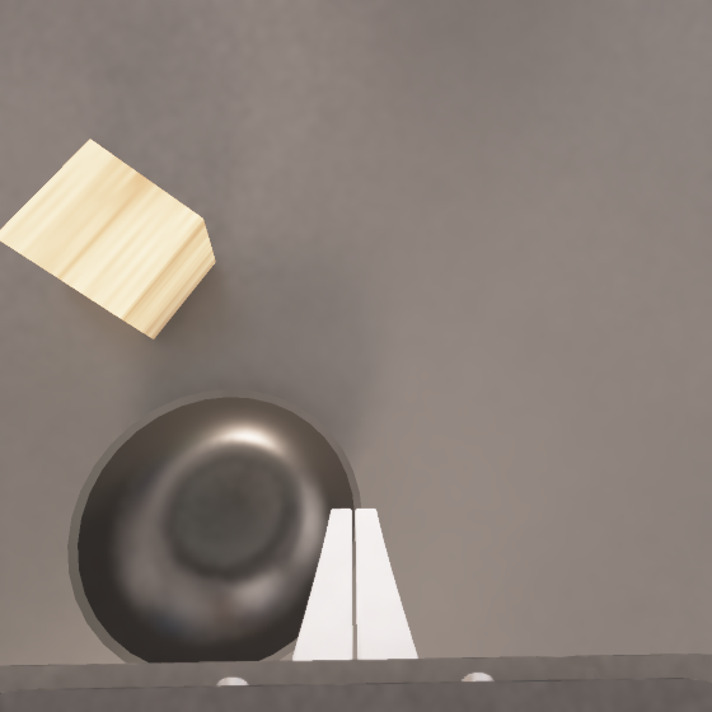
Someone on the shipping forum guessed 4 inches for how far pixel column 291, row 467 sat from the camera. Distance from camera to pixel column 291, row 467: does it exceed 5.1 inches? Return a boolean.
true
